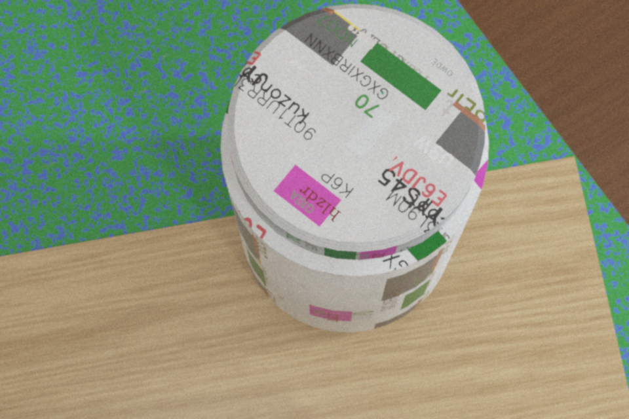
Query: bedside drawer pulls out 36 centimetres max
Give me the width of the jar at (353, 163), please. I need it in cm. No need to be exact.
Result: 7 centimetres
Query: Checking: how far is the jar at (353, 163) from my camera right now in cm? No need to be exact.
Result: 35 centimetres
